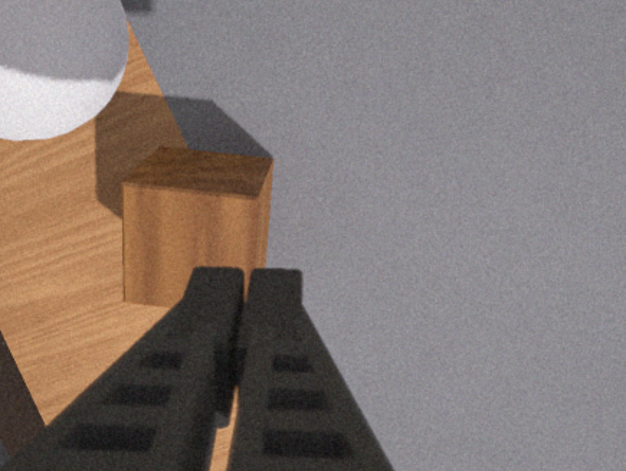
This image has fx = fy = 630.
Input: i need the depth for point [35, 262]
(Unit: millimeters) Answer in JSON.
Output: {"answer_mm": 226}
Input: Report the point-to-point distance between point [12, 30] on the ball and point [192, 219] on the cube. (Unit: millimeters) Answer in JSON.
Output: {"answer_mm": 65}
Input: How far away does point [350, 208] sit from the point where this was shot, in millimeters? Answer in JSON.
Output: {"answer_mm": 210}
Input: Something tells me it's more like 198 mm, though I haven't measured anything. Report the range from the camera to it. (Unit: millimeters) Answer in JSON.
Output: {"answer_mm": 210}
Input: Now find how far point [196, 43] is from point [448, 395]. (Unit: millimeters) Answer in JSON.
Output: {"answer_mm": 154}
